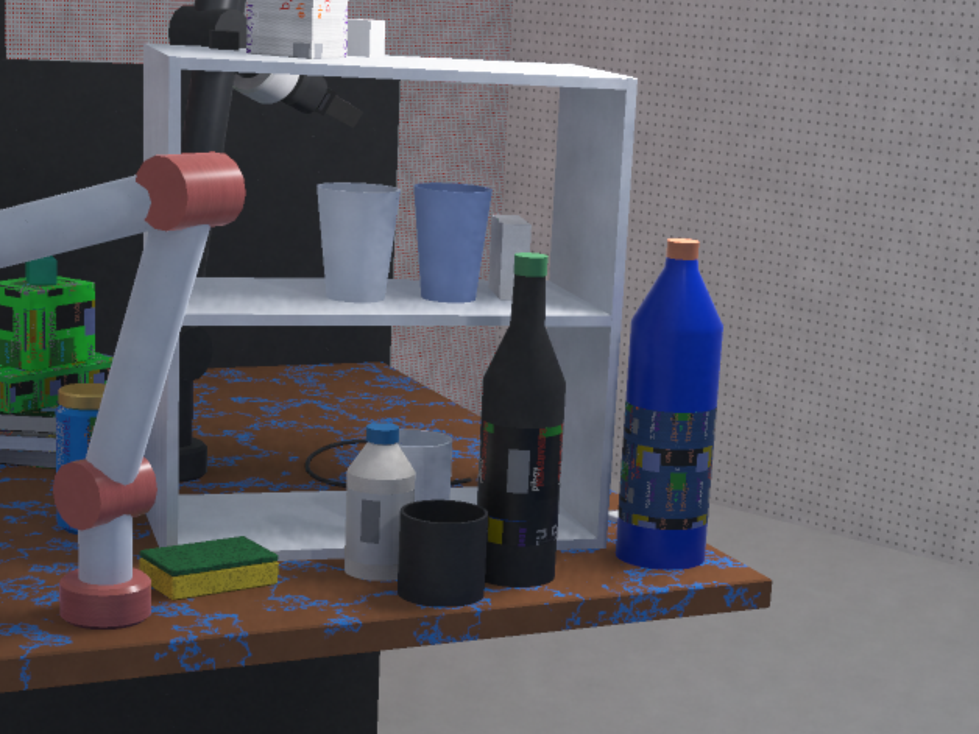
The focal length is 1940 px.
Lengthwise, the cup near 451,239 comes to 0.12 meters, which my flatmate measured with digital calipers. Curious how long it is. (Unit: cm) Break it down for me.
Real size = 12.0 cm (your figure)
No estimate is needed, so the answer is 12.0 cm.
